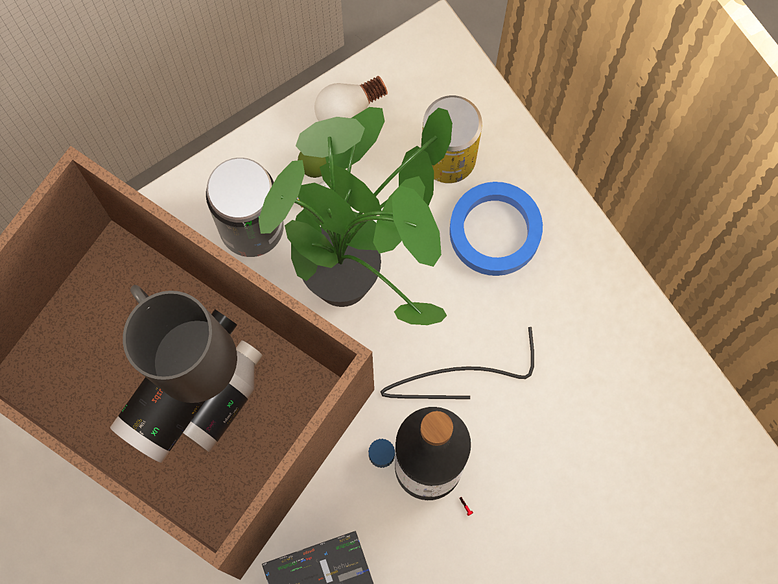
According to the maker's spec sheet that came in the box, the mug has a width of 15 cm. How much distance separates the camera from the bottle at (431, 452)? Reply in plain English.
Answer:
166 cm from the camera.
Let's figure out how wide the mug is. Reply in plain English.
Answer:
15 cm wide.
